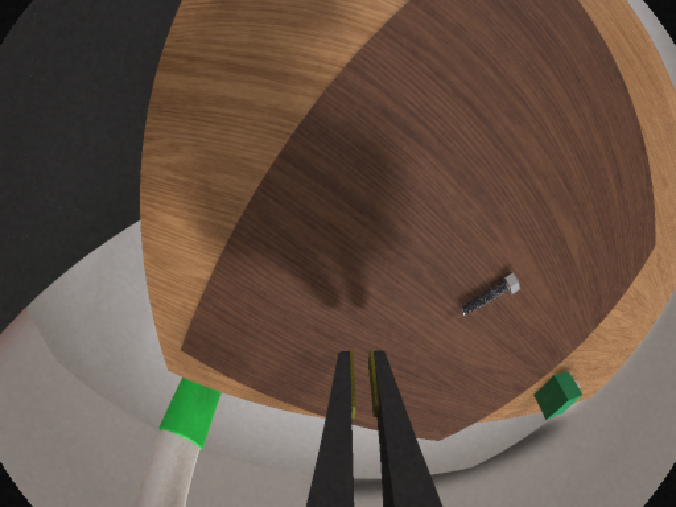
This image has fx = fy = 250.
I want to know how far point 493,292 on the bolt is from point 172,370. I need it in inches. 11.9 inches
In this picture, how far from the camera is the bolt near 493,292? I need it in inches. 5.3 inches
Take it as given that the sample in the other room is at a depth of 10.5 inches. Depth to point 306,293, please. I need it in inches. 5.7 inches
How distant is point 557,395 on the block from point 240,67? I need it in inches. 17.8 inches
